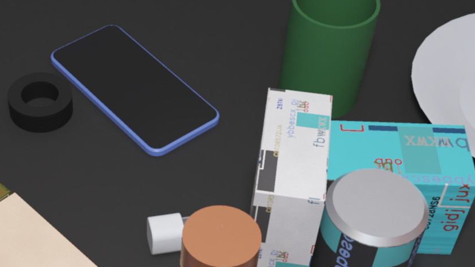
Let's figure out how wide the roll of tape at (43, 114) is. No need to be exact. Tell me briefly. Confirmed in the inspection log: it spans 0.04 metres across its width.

According to the information above, 0.04 metres.

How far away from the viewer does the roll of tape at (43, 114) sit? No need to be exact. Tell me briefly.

Depth: 0.61 metres.

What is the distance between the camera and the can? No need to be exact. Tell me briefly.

The camera is 0.46 metres from the can.

